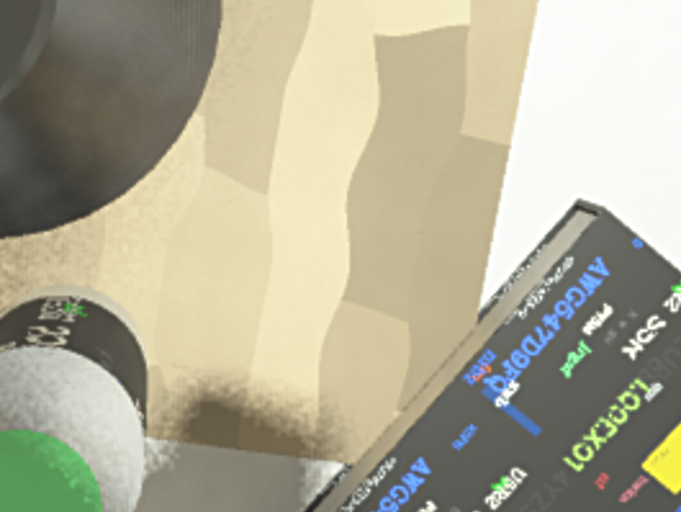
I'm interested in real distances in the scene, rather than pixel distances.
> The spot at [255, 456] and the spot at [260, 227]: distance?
6.4cm.
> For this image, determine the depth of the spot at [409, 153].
30.2cm.
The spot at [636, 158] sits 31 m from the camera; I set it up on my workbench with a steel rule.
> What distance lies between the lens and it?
That 31 m doesn't fit this picture. I'd estimate 31.4cm.
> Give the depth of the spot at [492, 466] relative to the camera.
30.2cm.
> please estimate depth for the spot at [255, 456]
31.3cm.
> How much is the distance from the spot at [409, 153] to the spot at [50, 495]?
14.8cm.
